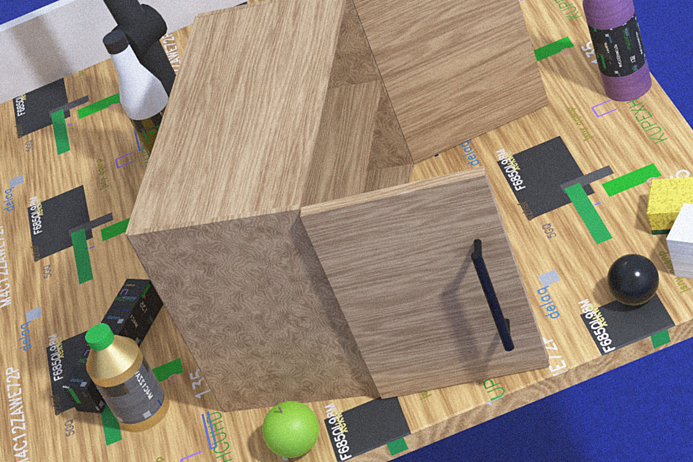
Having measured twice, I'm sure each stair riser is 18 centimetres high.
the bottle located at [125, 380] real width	6 centimetres
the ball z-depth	175 centimetres
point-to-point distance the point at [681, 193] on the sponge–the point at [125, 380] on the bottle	67 centimetres
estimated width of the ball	6 centimetres
